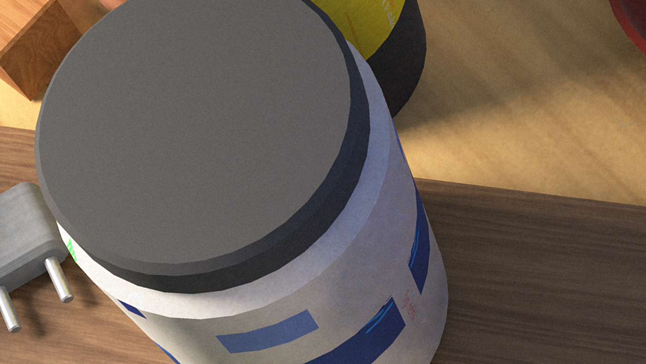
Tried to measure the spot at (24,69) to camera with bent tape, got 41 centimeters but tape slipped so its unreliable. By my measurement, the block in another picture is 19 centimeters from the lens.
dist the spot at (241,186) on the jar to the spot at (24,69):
19 centimeters
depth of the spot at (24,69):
46 centimeters
